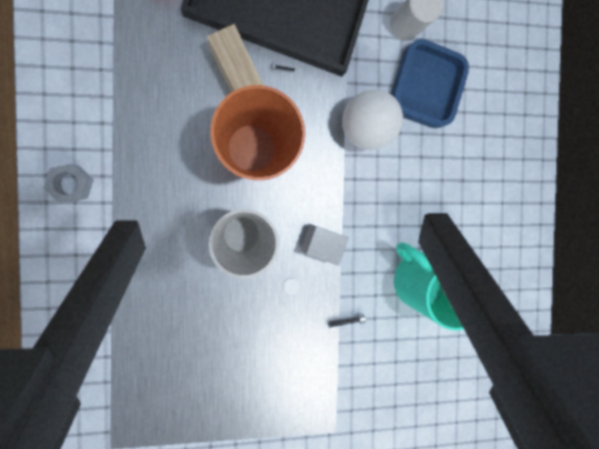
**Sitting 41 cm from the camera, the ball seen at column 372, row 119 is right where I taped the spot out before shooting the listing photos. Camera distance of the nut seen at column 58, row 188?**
About 41 cm

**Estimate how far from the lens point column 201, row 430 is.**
About 47 cm

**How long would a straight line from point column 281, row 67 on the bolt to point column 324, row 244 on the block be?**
About 23 cm

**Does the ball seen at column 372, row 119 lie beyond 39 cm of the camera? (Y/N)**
Y

